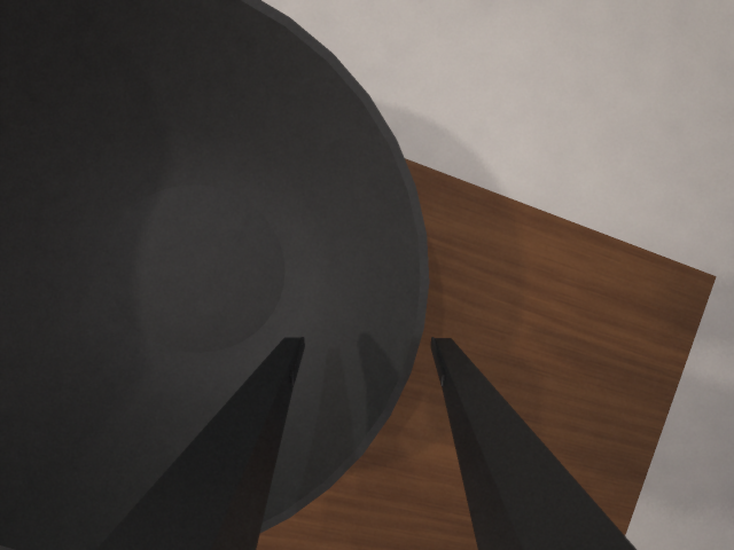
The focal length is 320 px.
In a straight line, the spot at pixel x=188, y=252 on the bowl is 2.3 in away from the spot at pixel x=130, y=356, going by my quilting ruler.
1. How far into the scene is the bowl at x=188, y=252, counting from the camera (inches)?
6.4 in
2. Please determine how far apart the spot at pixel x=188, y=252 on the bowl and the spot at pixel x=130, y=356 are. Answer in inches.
2.3 in
